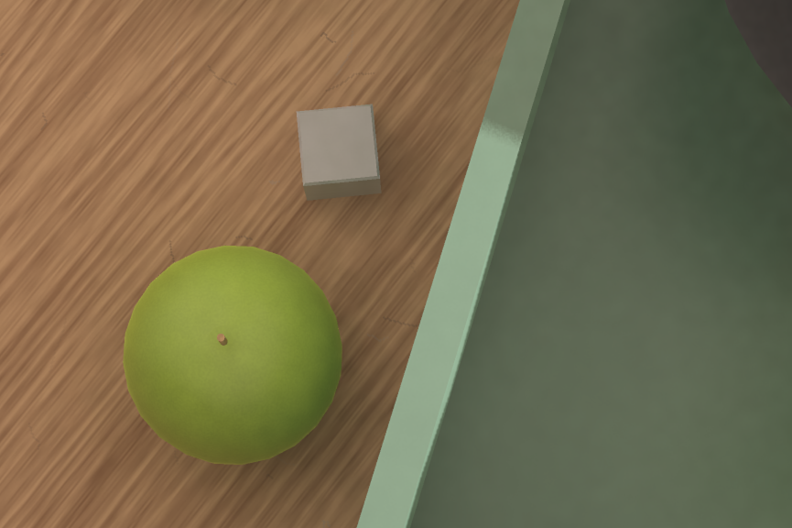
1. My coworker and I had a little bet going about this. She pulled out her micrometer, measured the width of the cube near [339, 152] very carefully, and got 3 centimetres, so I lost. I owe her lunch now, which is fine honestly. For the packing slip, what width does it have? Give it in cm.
3
